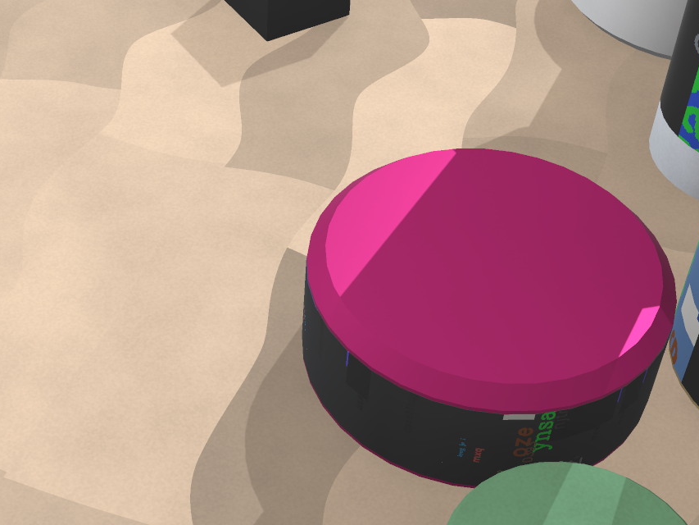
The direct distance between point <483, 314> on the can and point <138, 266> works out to 0.1 m.
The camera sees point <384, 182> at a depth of 0.32 m.
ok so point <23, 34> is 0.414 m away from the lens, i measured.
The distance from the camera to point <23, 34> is 0.414 m.
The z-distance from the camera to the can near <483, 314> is 0.291 m.
